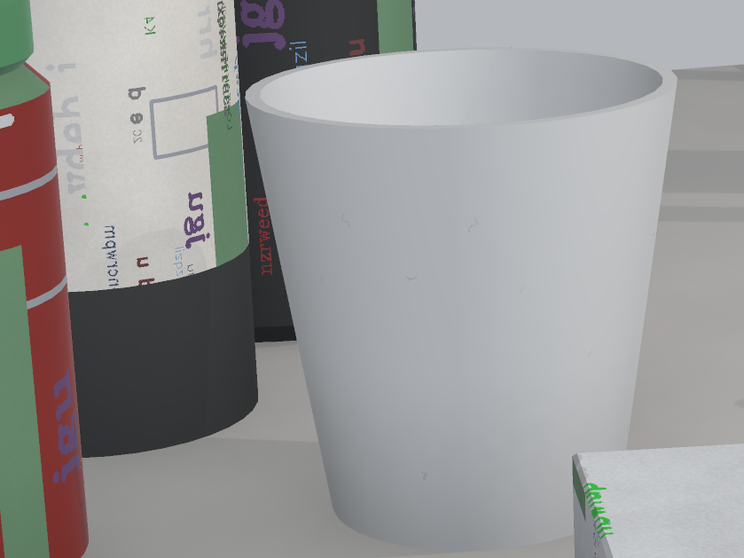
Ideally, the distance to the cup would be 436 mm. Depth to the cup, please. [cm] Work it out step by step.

Actual size ≈ 7.4 cm
Endpoints: (288, 298), (646, 298)
Size in pixels = 646 − 288 = 358 px
Focal length ≈ 2340 px
Depth = focal length × actual size ÷ size in pixels = 2340 × 7.4 ÷ 358 = 48.4 cm
